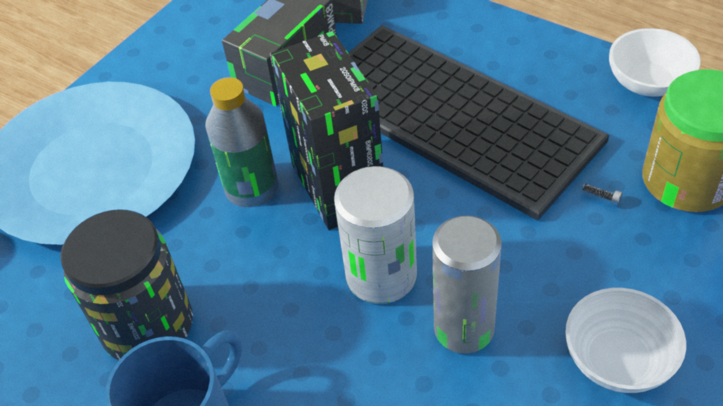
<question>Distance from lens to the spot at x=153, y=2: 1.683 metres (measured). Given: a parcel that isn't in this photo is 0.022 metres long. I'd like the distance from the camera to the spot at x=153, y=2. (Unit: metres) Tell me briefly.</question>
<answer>1.683 metres, going by the figure you gave.</answer>
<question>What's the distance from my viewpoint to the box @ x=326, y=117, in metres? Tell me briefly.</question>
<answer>The camera is 0.585 metres from the box @ x=326, y=117.</answer>
